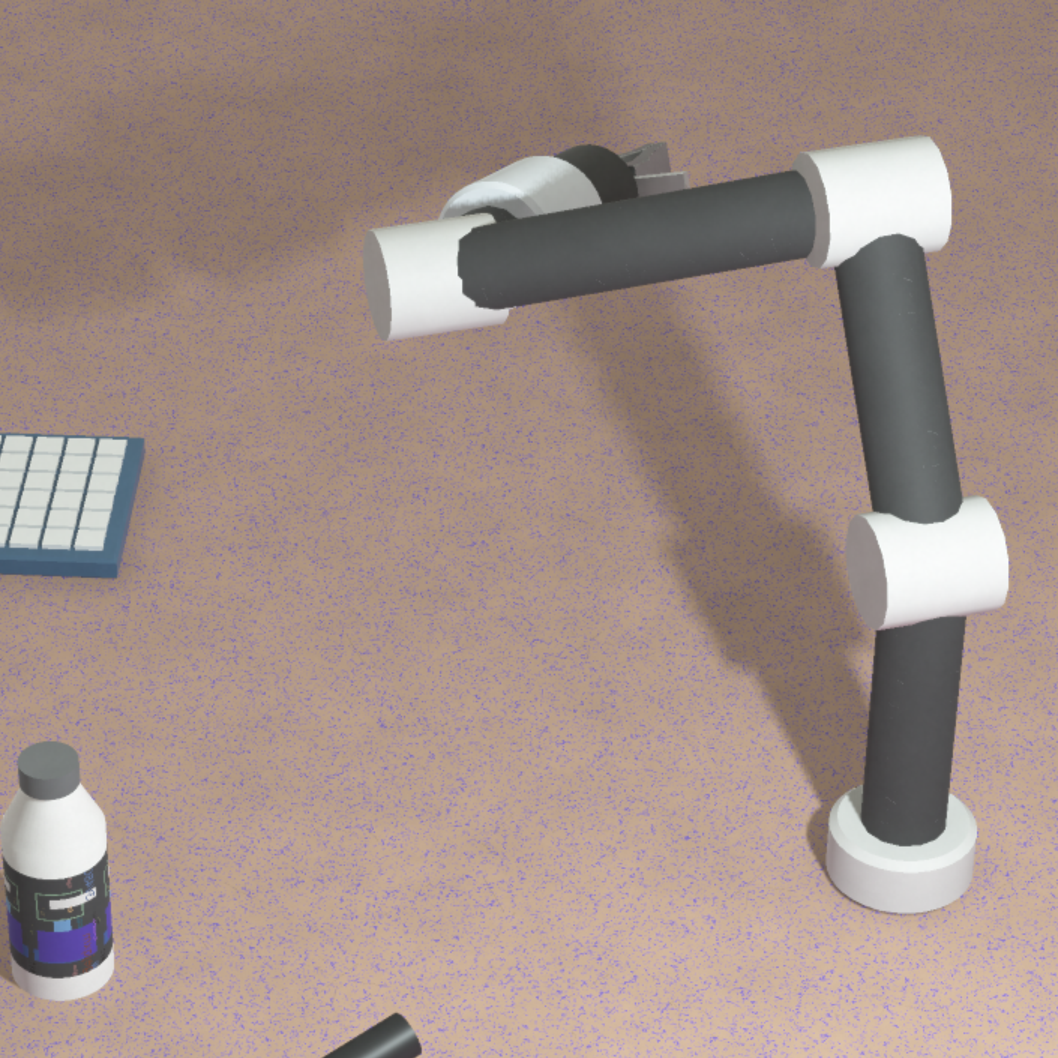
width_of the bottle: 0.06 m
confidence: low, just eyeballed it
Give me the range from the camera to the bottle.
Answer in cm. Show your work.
True size ≈ 5.0 cm
Endpoints: (5, 874), (106, 867)
Size in pixels = √((106 - 5)² + (874 - 867)²) = 101 px
Focal length ≈ 3890 px
Distance = focal length × true size / size in pixels = 3890 × 5.0 / 101 = 192.6 cm
